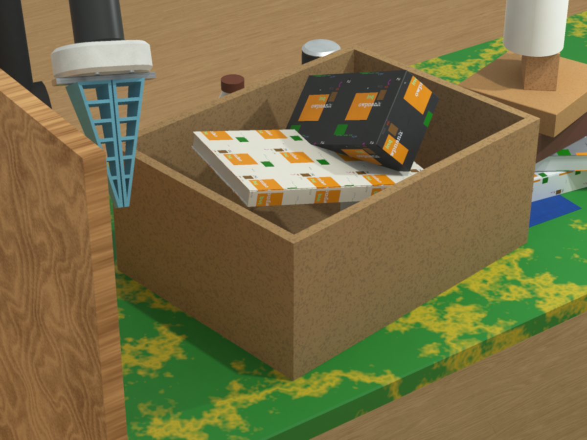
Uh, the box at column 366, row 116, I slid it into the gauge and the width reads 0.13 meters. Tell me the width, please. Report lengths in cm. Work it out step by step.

Actual span ~ 13.0 cm (given)
There's nothing to calculate: the width is 13.0 cm.
